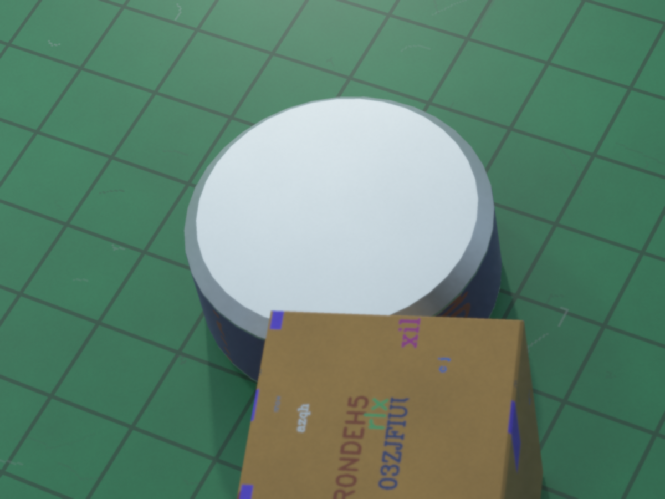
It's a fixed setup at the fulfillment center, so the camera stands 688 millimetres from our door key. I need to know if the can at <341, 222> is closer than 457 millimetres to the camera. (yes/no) no
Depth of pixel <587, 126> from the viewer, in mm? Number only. 737
